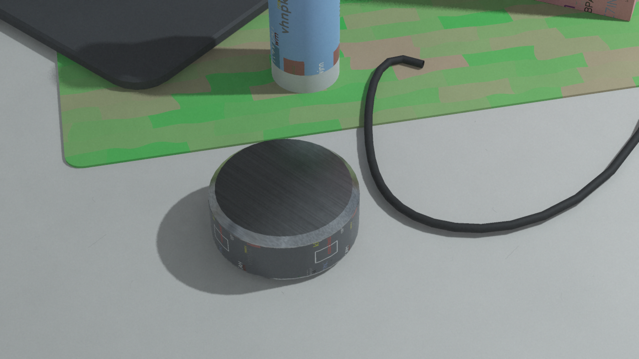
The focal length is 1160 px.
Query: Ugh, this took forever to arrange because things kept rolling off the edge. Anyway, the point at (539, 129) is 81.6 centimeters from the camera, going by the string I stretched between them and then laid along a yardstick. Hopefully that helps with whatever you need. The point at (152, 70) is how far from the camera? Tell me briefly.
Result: Depth: 84.5 centimeters.
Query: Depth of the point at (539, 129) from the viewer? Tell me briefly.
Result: 81.6 centimeters from the camera.
